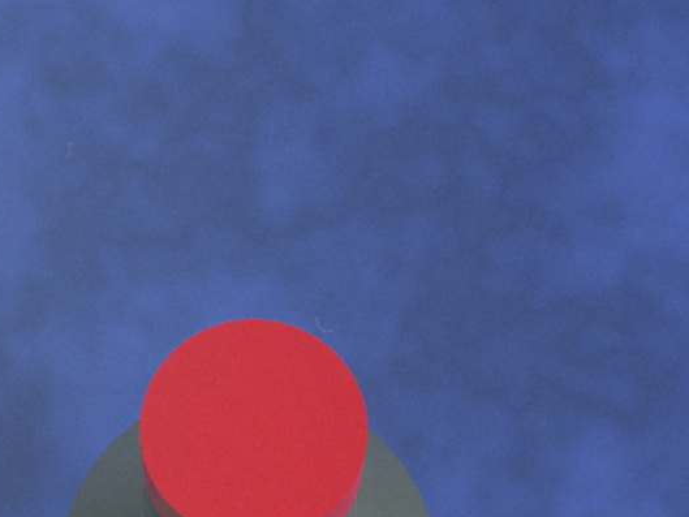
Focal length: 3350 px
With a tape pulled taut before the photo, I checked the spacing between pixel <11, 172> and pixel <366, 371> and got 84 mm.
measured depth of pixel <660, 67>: 698 mm
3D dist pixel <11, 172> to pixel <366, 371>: 84 mm
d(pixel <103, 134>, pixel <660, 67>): 116 mm
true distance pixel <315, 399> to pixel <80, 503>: 94 mm
